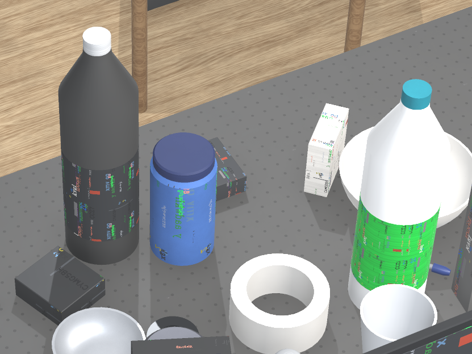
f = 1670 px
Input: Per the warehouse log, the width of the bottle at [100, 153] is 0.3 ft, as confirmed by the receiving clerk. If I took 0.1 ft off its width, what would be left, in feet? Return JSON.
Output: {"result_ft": 0.2}
